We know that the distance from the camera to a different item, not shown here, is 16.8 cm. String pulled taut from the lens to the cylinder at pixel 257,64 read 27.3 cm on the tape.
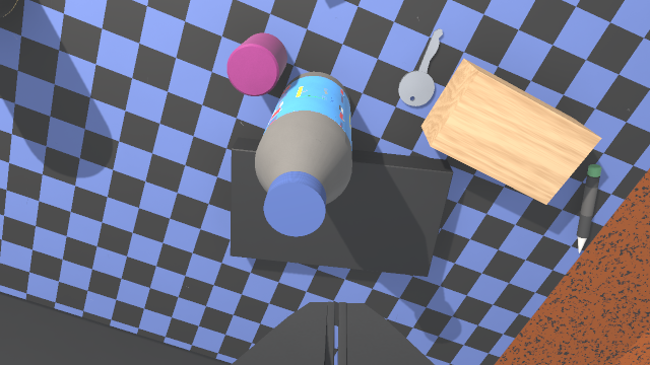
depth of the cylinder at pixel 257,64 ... 27.3 cm
